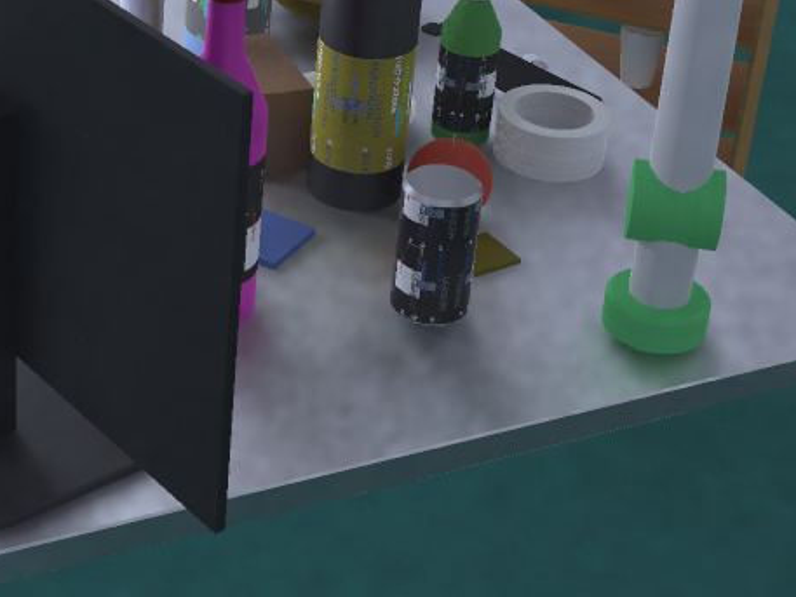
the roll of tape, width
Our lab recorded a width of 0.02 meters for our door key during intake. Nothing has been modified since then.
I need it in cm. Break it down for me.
Depth ≈ 189.1 cm
Opposite edges: (497, 124), (605, 141)
Apparent size = sqrt((605 - 497)^2 + (141 - 124)^2) = 109 px
Focal length ≈ 2010 px
True size = depth * apparent size / focal length = 189.1 * 109 / 2010 = 10.3 cm
